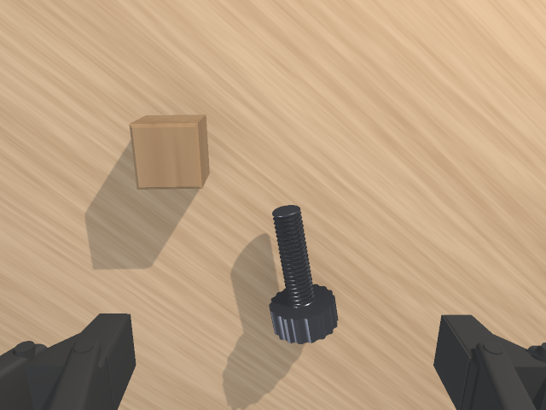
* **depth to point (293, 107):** 18 centimetres
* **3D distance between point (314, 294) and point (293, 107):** 7.9 centimetres
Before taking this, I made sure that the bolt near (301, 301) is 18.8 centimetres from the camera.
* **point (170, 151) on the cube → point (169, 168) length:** 0.6 centimetres
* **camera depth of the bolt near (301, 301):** 18.8 centimetres
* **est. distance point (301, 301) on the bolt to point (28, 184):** 12.7 centimetres
